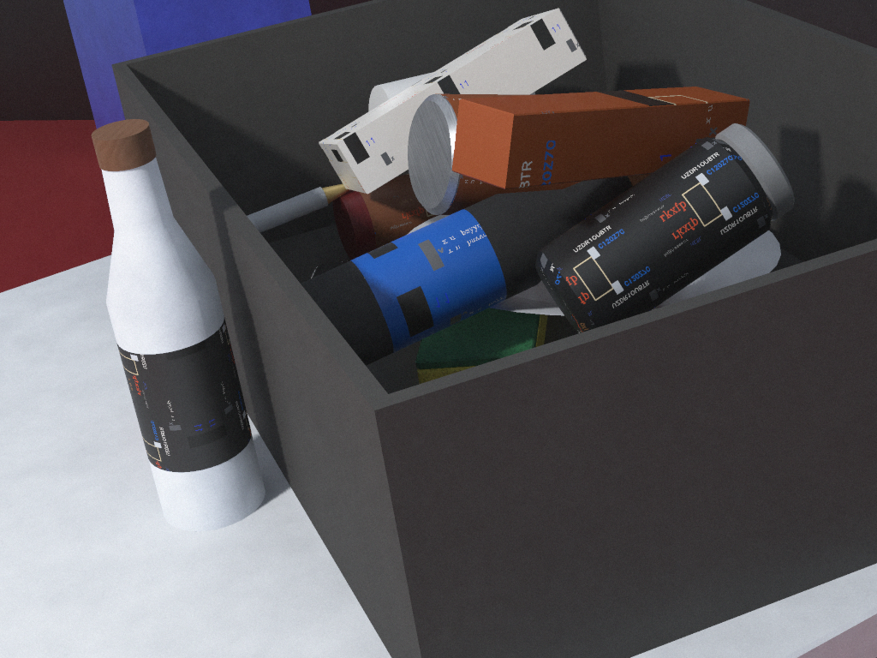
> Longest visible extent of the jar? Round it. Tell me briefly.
Looks like 15 cm.
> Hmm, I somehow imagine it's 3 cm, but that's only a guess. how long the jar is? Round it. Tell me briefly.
Somewhere around 15 cm.
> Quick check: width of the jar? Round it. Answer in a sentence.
I'd put it at 6 cm.
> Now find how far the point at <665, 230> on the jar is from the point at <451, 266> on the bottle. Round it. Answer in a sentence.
They're about 13 cm apart.
